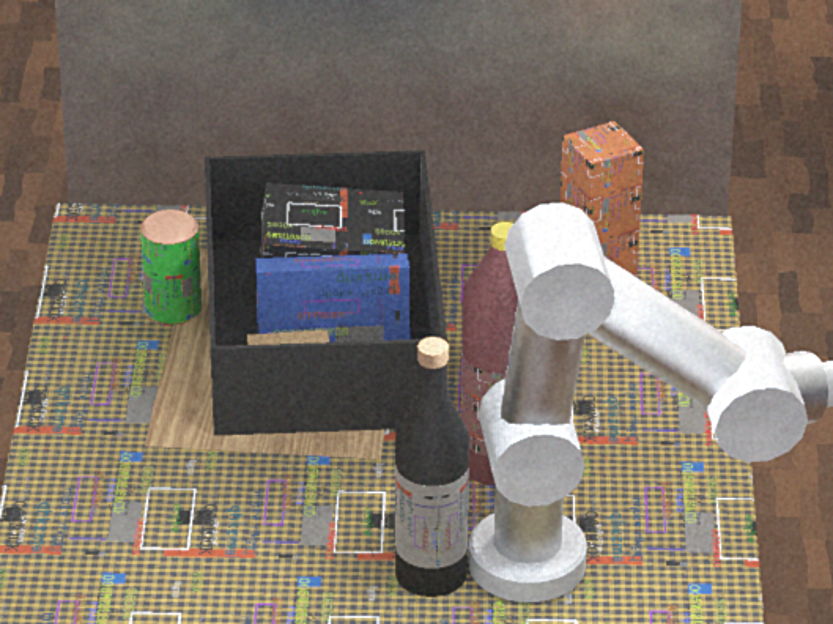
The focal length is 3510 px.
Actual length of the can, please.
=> It's 0.4 feet long.
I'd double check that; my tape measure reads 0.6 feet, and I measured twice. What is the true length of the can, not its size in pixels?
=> 0.6 feet, going by the figure you gave.
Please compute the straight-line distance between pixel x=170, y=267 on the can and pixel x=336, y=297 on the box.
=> Straight line: 0.9 feet.
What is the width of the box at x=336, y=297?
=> 0.4 feet
